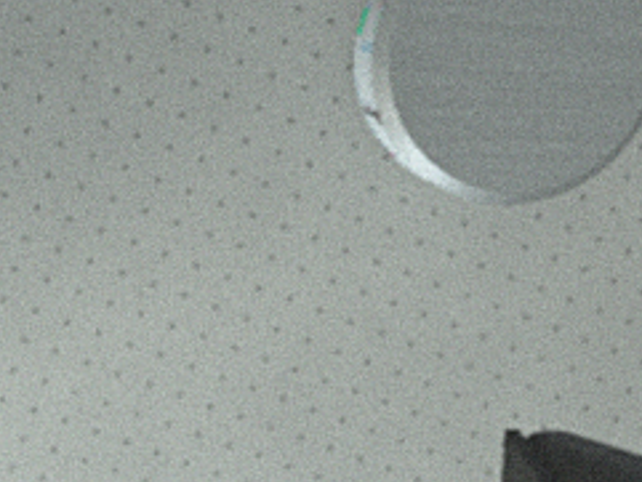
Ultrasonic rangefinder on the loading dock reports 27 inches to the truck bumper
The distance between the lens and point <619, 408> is 13.8 inches.
